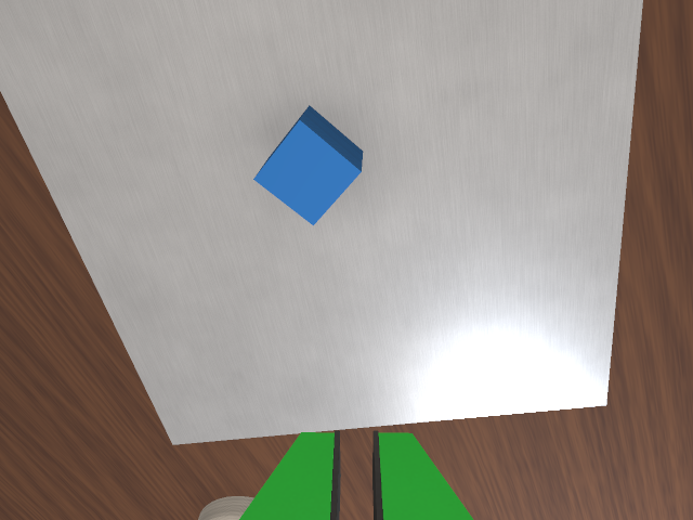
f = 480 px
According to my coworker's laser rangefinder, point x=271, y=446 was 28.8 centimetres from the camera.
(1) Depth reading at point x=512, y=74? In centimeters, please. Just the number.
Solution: 18.4
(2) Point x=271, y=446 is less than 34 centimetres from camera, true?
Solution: Yes
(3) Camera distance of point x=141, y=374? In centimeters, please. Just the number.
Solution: 26.4
